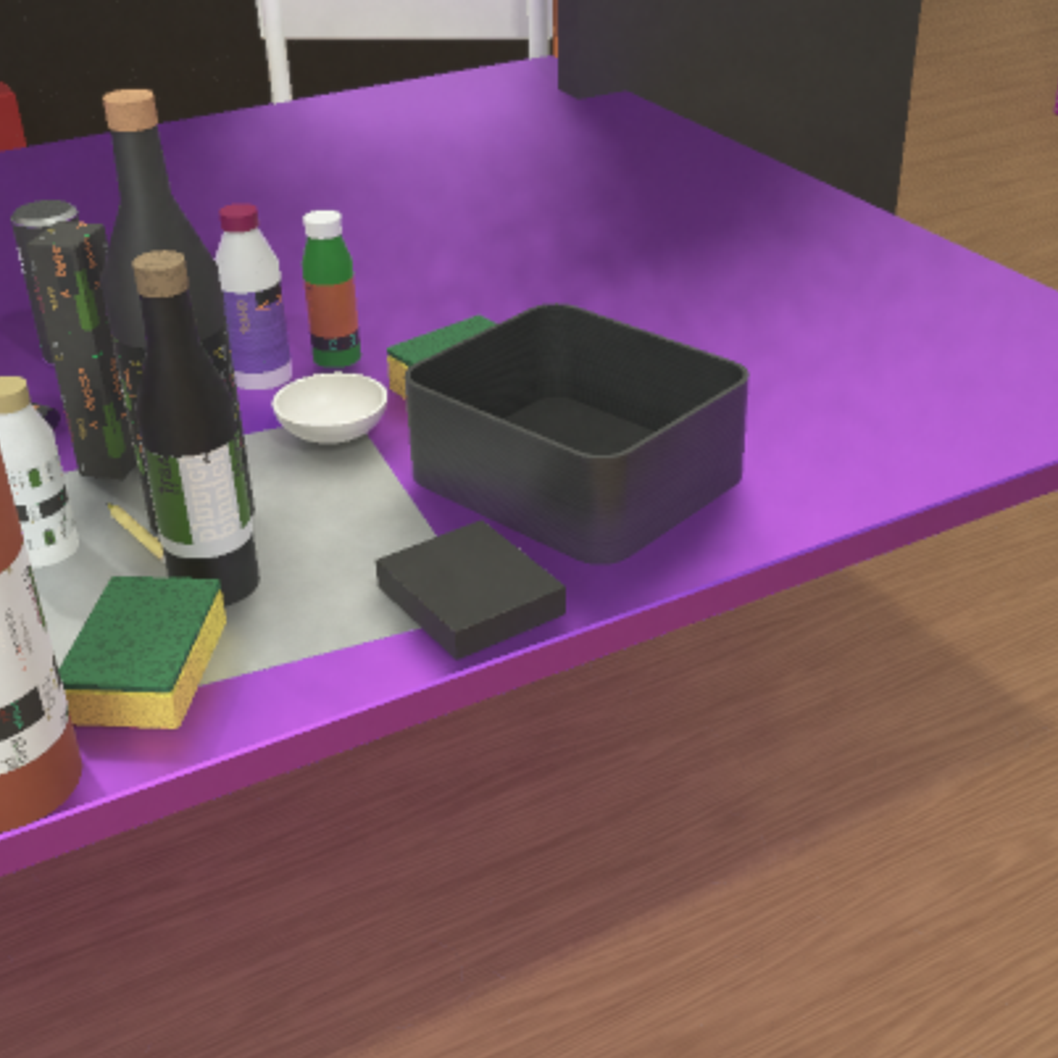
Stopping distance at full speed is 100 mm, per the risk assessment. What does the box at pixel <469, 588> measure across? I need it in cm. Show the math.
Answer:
Depth ≈ 95.9 cm
Opposite edges: (408, 613), (531, 561)
Size in pixels = √((531 - 408)² + (613 - 561)²) = 134 px
Focal length ≈ 1480 px
Real size = depth × size in pixels / focal length = 95.9 × 134 / 1480 = 8.7 cm
